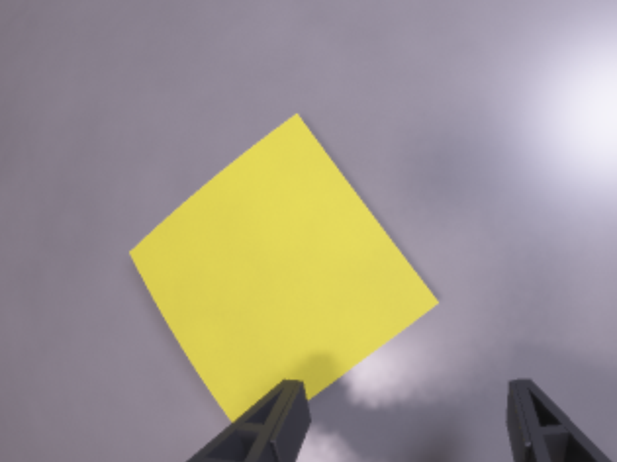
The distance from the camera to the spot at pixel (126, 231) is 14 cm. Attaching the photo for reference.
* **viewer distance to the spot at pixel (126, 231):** 14 cm
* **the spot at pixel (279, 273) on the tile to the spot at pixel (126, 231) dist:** 5.8 cm
